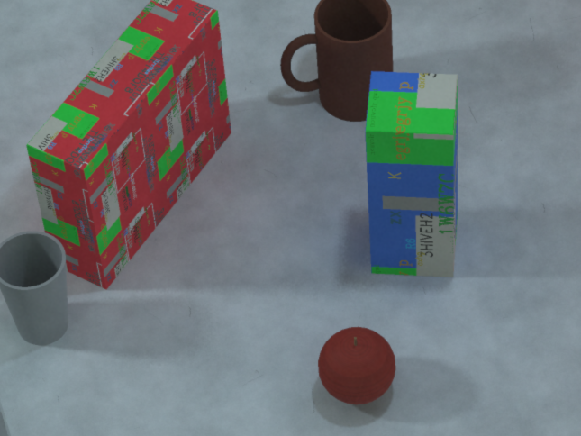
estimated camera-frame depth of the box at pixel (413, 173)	2.03 metres
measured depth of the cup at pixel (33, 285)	2.12 metres
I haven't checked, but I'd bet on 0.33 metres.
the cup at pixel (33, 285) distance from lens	2.12 metres
